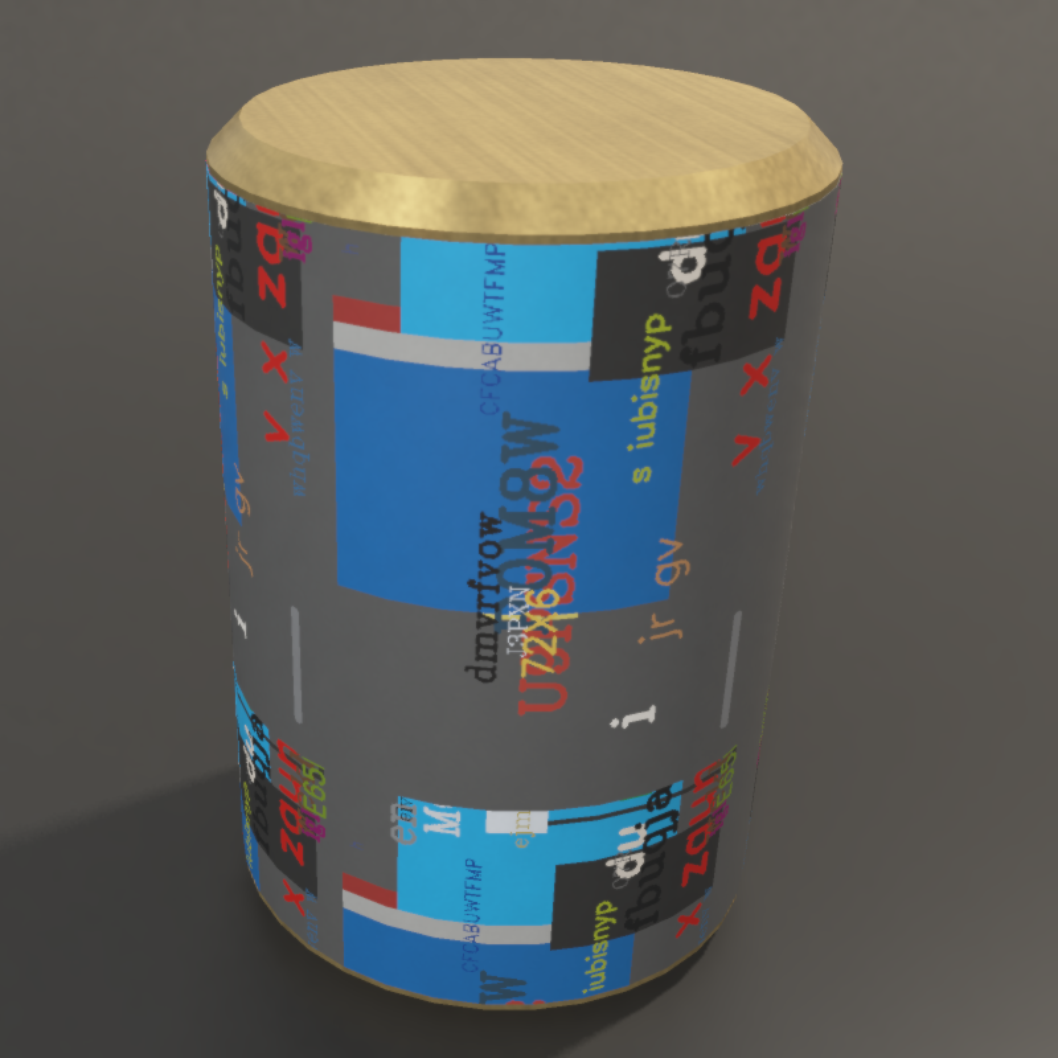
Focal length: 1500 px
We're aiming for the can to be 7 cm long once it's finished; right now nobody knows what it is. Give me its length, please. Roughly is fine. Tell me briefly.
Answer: The longest visible dimension of the can is 12 cm.
